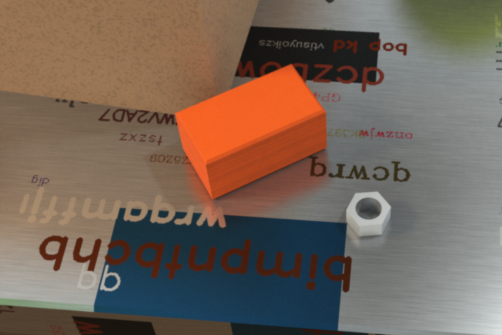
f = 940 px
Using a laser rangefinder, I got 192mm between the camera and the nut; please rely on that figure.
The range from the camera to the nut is 192mm.
